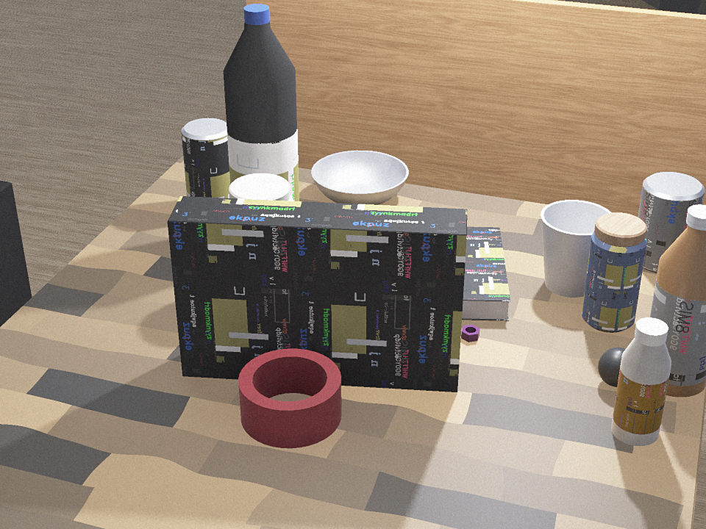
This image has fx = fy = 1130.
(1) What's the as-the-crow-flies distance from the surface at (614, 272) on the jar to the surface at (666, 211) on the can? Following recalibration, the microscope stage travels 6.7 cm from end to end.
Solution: Approximately 16 cm.
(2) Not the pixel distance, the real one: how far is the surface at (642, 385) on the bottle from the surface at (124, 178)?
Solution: Approximately 264.4 cm.
